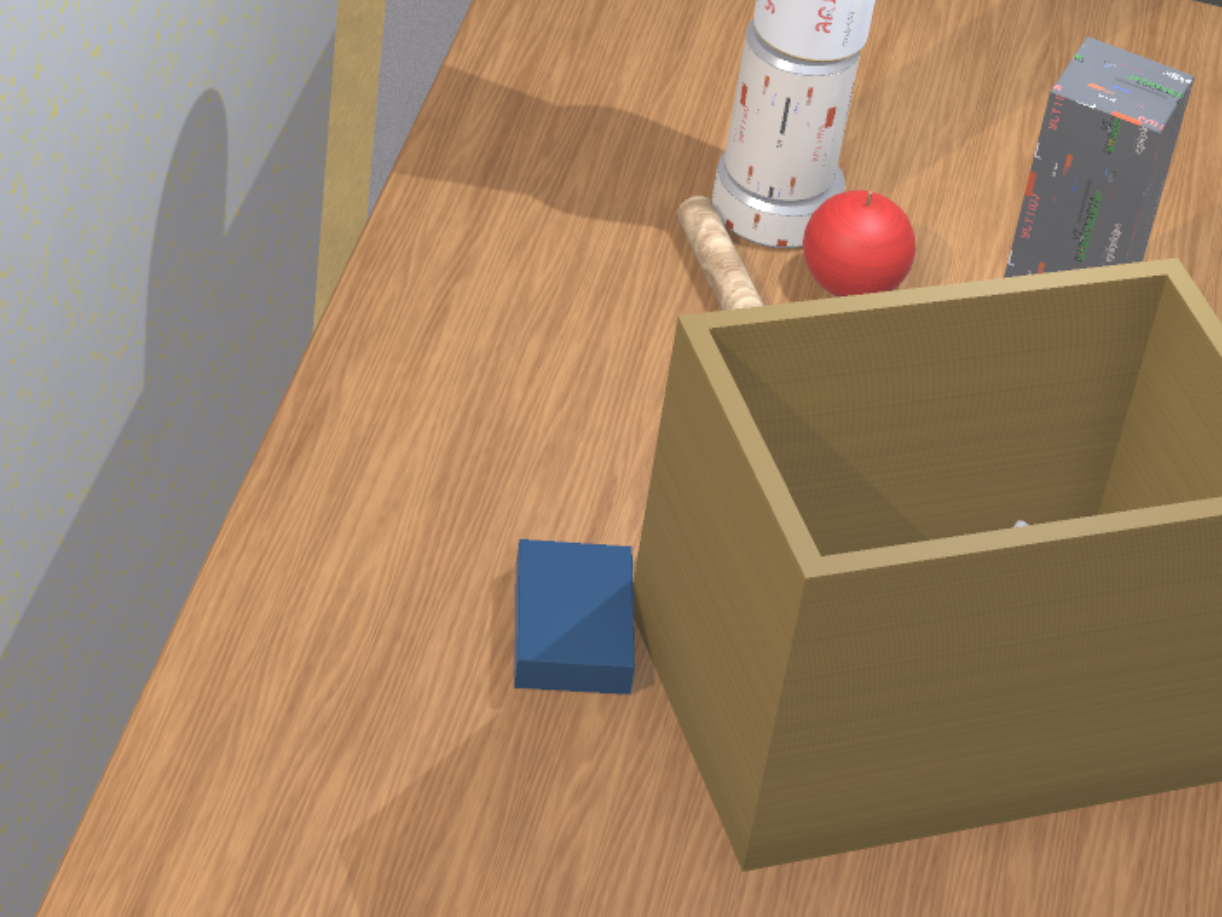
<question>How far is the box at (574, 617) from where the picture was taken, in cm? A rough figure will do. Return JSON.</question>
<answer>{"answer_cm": 180}</answer>
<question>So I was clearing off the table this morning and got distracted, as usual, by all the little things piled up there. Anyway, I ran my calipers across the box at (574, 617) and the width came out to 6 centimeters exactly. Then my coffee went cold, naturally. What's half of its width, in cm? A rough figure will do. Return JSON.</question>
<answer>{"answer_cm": 3}</answer>
